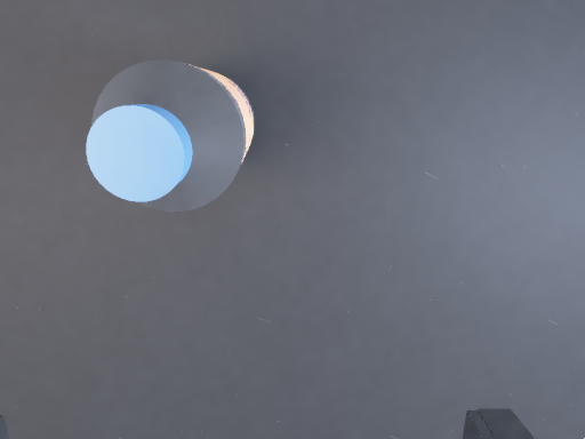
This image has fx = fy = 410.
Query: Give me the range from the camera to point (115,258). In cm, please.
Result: About 28 centimetres.
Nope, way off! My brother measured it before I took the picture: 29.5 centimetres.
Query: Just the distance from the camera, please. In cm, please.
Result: 29.5 centimetres.
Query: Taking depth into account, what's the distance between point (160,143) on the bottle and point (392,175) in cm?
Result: About 19 centimetres.
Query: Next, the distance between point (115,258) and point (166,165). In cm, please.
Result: About 18.8 centimetres.
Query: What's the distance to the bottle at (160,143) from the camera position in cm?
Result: About 13.2 centimetres.
